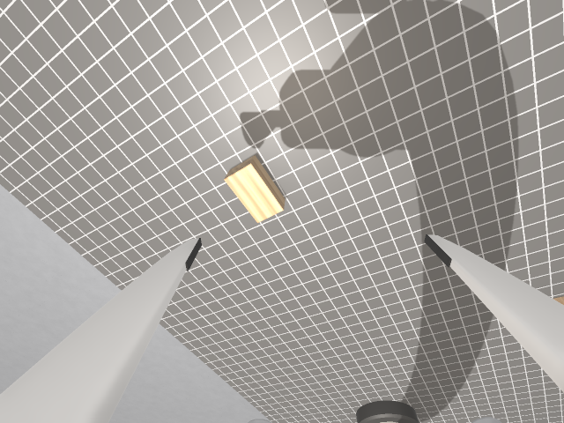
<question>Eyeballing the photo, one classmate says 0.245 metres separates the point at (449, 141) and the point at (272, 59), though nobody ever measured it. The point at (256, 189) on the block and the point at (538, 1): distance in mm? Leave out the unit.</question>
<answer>204</answer>
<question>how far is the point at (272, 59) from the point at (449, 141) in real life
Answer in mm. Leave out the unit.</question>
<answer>140</answer>
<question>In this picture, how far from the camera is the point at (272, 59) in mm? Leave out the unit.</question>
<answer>179</answer>
